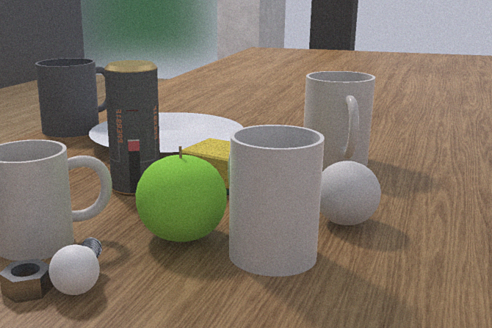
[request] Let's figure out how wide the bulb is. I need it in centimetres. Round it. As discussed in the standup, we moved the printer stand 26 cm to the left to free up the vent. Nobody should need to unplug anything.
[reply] 3
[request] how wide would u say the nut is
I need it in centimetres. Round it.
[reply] 3
